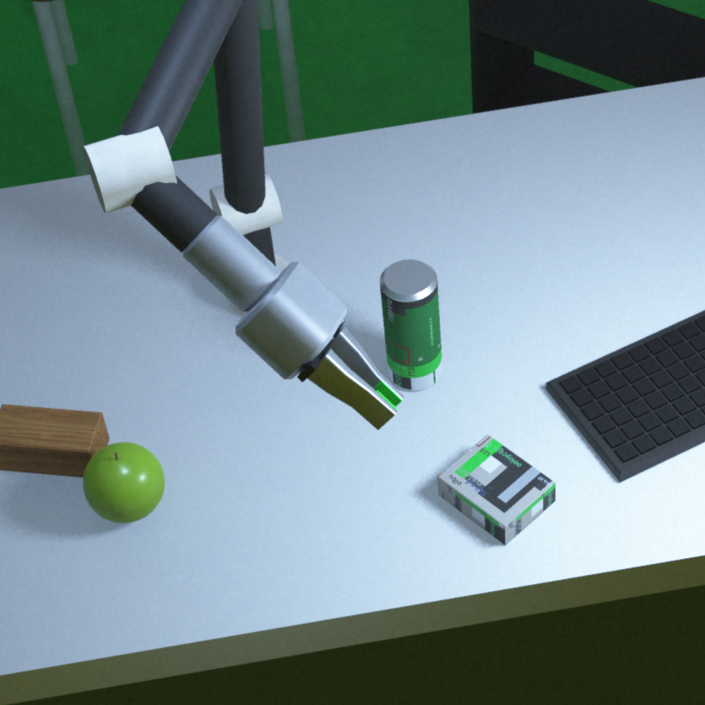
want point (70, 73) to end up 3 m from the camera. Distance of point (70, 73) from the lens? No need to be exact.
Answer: 3.4 m
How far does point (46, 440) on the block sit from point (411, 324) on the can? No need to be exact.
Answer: 0.4 m
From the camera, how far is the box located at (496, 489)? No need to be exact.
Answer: 1.6 m
